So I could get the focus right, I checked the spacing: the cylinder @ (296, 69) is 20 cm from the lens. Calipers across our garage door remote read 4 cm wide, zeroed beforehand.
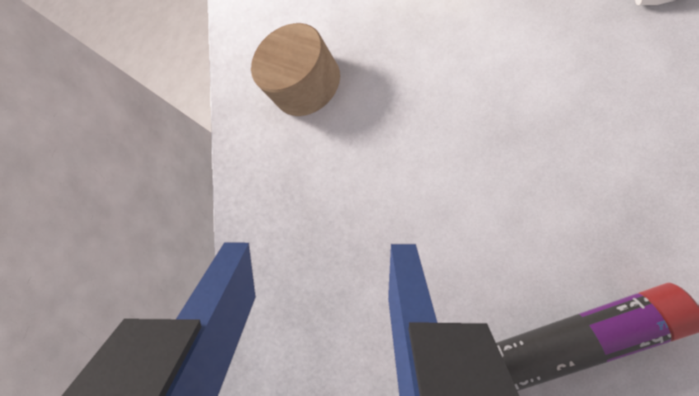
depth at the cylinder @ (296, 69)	20 cm
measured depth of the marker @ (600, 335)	13 cm
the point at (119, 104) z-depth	48 cm
